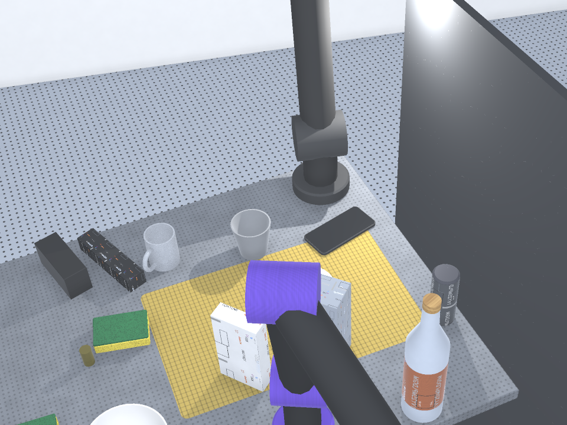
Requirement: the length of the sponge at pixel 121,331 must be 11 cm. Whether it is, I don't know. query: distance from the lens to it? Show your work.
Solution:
Real span ≈ 11.4 cm
Endpoints: (92, 335), (149, 326)
Apparent span = sqrt((149 - 92)^2 + (335 - 326)^2) = 58 px
Focal length ≈ 860 px
Depth = focal length * real span / apparent span = 860 * 11.4 / 58 = 169.0 cm
